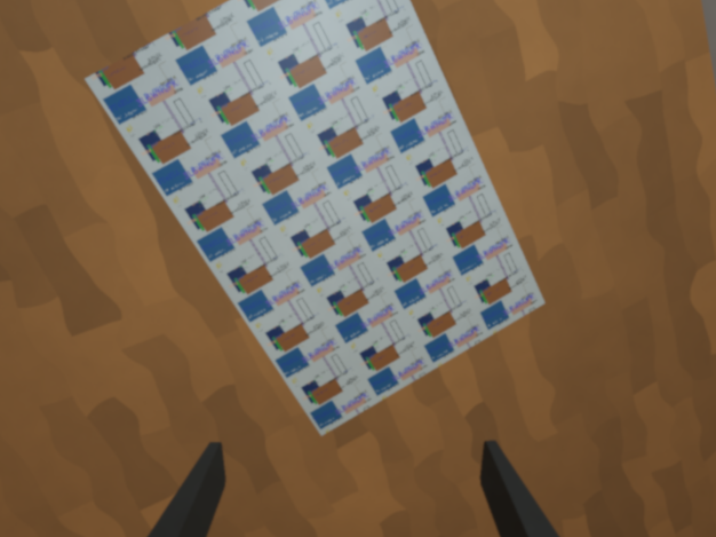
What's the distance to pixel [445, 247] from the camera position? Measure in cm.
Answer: Depth: 31.6 cm.
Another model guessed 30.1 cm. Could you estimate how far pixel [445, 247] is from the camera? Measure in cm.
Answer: 31.6 cm from the camera.
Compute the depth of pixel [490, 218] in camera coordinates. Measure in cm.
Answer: Approximately 31.7 cm.
